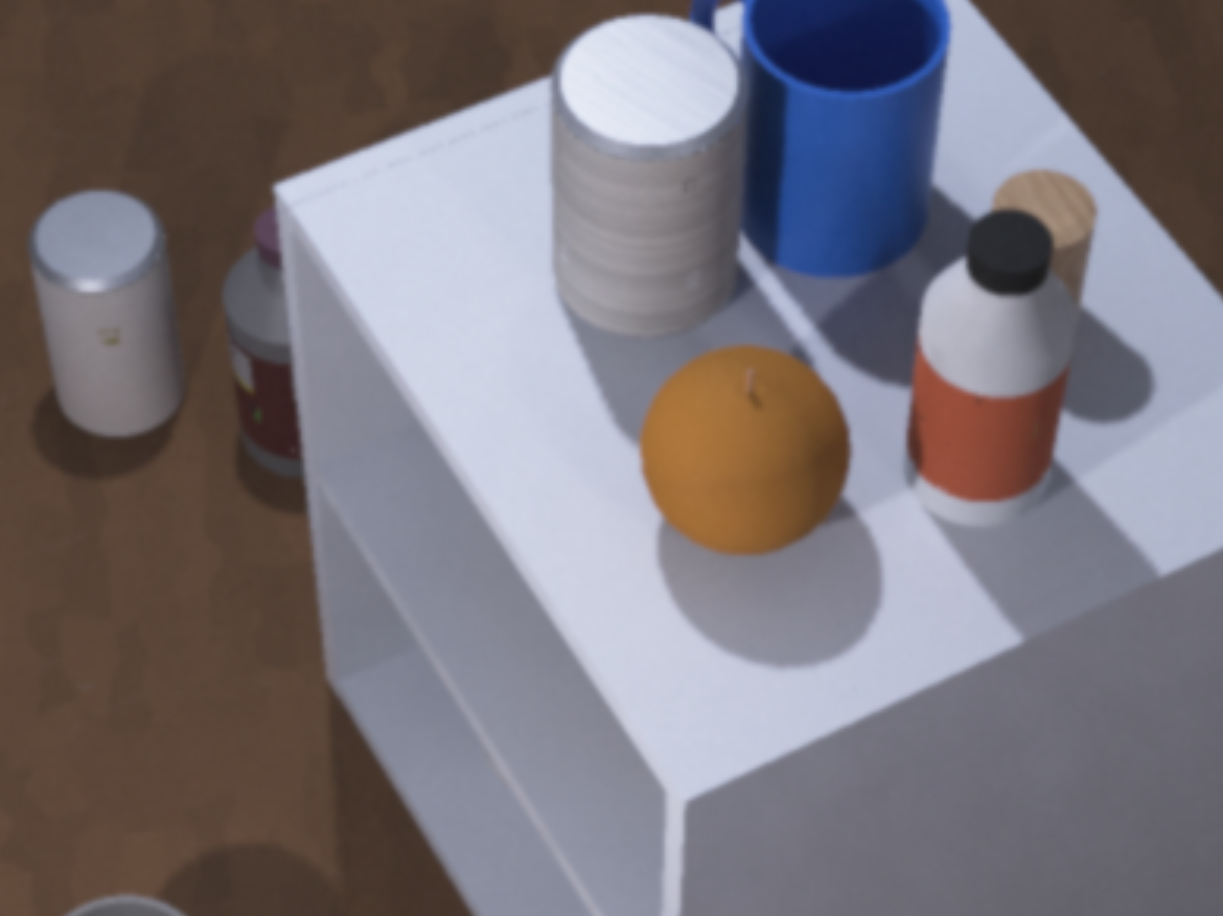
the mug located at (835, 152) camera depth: 1.32 m
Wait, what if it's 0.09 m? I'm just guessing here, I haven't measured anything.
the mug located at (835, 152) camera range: 1.32 m
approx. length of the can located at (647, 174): 0.13 m
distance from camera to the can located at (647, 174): 1.28 m
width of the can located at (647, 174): 0.07 m
